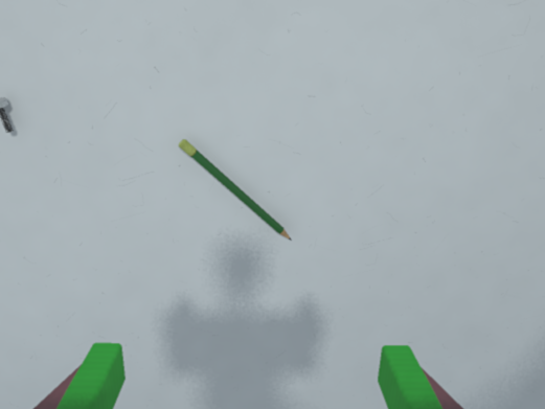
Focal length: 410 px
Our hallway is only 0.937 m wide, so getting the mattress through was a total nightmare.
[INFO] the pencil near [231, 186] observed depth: 0.321 m
